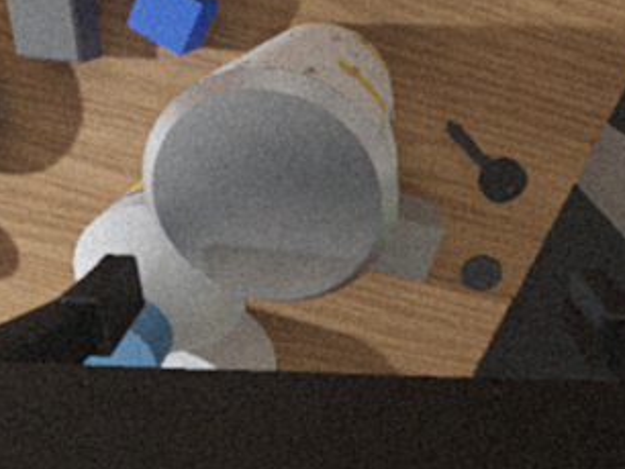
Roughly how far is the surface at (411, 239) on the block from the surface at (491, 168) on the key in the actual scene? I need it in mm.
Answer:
~54mm
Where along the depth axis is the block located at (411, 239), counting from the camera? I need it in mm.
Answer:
Maybe 225mm.
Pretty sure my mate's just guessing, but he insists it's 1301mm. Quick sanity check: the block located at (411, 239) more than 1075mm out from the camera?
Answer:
no
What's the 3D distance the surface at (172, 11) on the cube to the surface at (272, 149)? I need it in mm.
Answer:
Roughly 118mm in a straight line.
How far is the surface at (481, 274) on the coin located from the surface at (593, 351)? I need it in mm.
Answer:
Straight line: 160mm.
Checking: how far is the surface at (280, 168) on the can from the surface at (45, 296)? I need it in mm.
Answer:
Somewhere around 252mm.
